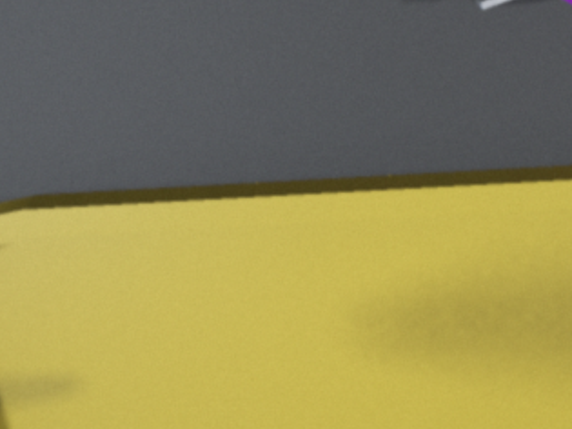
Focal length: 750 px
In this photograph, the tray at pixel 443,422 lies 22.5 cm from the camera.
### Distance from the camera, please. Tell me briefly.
Depth: 22.5 cm.

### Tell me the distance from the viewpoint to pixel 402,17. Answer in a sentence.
The depth is 18.2 cm.

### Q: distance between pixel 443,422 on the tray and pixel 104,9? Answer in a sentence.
It comes to 15 cm.

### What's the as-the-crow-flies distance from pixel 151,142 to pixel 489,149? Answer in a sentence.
I get 8.7 cm.

